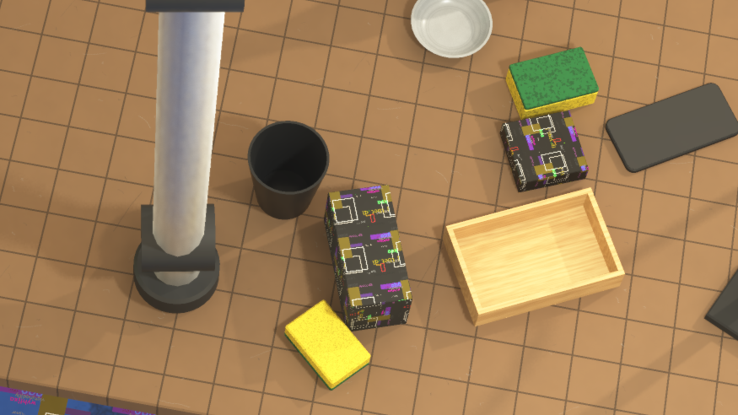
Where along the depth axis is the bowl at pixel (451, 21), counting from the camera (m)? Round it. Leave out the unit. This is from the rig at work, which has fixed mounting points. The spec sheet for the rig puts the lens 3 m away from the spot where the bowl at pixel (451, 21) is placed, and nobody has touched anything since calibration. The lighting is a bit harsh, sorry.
3
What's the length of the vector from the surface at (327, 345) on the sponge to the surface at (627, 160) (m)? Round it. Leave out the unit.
0.4
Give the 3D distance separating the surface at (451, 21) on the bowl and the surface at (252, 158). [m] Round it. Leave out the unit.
0.3
